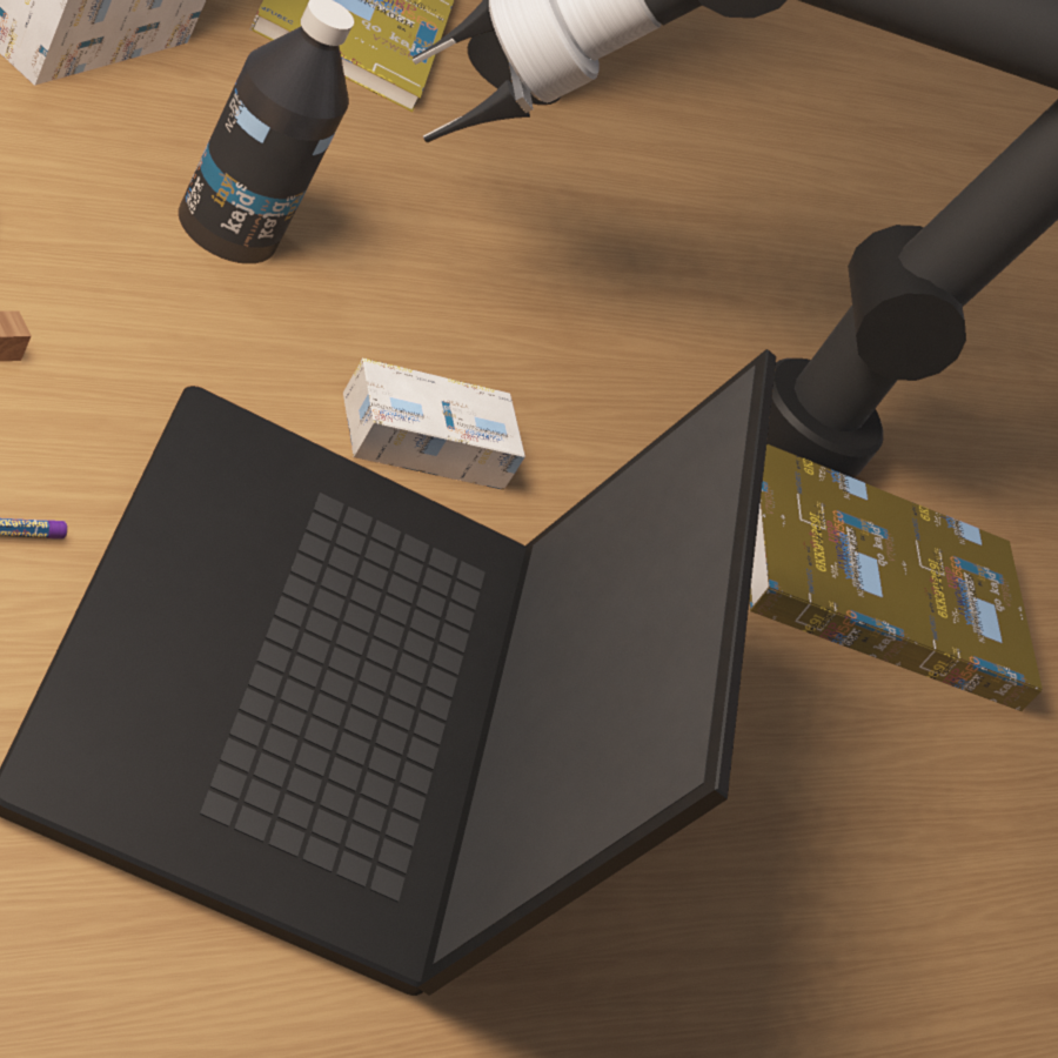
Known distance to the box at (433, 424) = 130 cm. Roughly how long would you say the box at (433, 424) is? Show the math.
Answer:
Depth = 130.0 cm (your figure)
Endpoints: (345, 405), (521, 443)
Apparent size = sqrt((521 - 345)^2 + (443 - 405)^2) = 180 px
Focal length: about 2110 px
True size = depth * apparent size / focal length = 130.0 * 180 / 2110 = 11.1 cm
